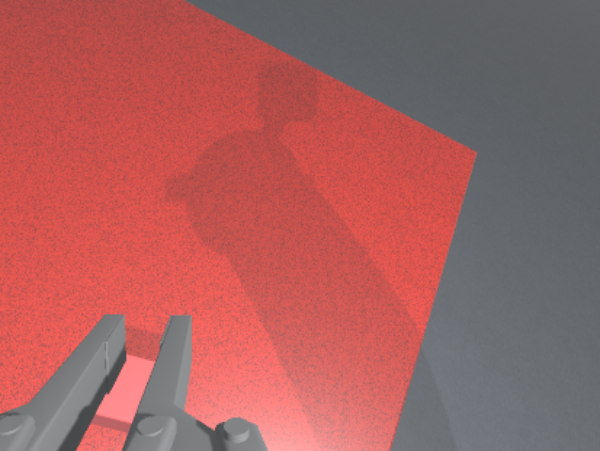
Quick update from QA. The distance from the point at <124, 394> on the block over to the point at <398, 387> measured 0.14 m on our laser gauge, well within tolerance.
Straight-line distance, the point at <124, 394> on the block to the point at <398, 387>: 0.14 m.
